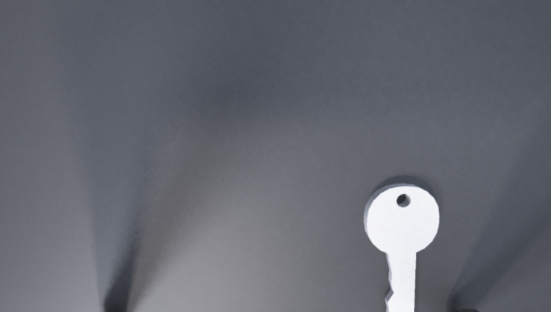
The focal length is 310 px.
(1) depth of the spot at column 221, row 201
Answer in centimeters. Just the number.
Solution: 8.9
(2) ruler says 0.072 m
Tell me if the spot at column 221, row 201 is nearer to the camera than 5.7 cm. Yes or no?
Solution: No
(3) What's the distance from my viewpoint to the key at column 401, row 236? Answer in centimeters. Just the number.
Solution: 7.1
